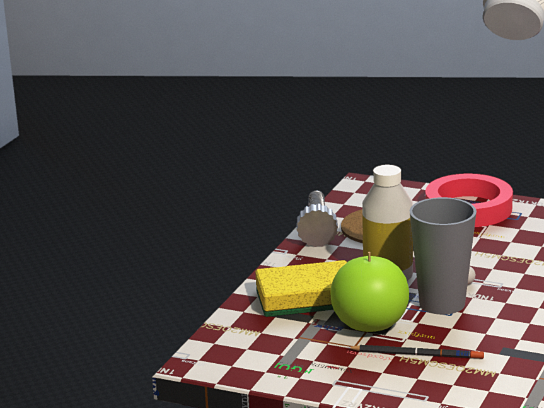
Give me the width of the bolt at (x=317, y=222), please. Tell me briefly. Somewhere near 5 cm.
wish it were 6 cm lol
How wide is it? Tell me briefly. The bolt at (x=317, y=222): about 5 cm.
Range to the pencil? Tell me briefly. It's roughly 173 cm from the lens.
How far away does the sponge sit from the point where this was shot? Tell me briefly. The camera is 182 cm from the sponge.
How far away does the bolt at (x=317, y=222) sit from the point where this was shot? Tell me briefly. Approximately 195 cm.
